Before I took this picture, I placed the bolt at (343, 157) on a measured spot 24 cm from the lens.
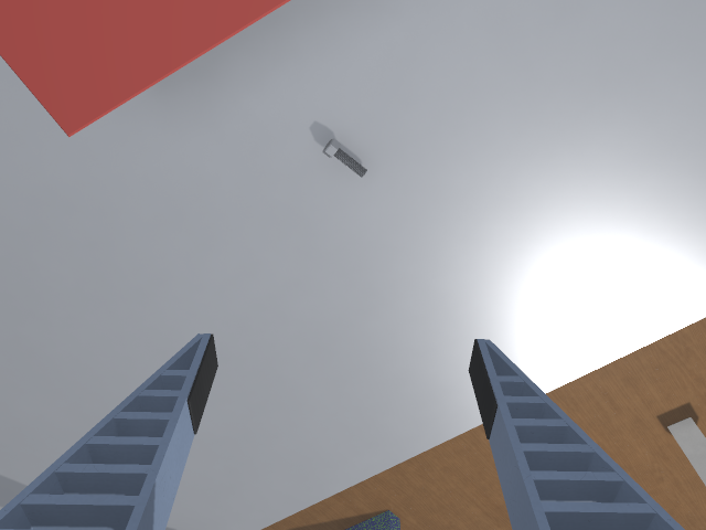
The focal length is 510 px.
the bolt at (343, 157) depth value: 24 cm
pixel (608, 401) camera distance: 139 cm
